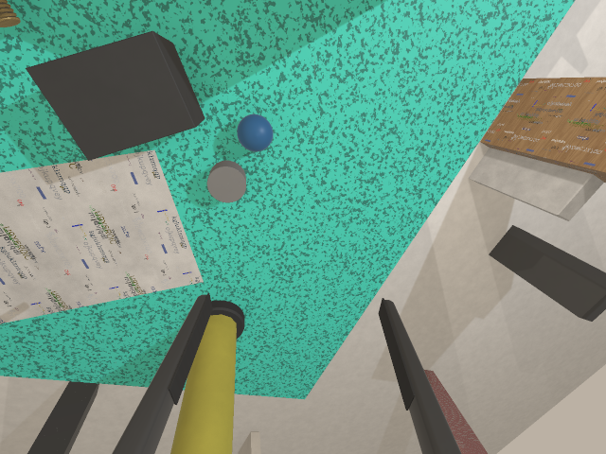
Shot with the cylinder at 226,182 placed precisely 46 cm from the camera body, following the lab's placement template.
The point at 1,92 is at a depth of 38.3 cm.
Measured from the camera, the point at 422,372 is 10.3 cm away.
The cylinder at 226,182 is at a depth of 46 cm.
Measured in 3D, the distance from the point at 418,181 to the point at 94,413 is 318.1 cm.
